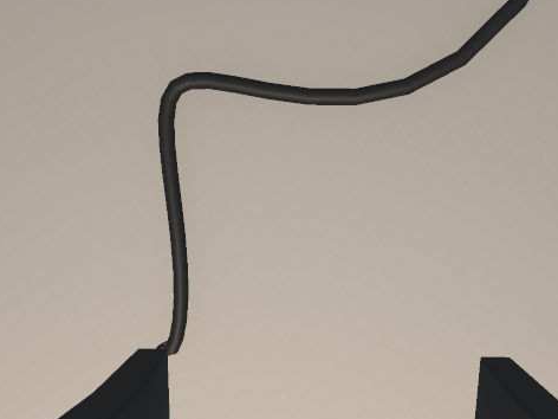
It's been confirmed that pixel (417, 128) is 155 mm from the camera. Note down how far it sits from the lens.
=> 155 mm
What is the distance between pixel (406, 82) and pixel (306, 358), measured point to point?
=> about 108 mm
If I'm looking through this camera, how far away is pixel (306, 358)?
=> about 172 mm
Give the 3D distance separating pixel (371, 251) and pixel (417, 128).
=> about 47 mm
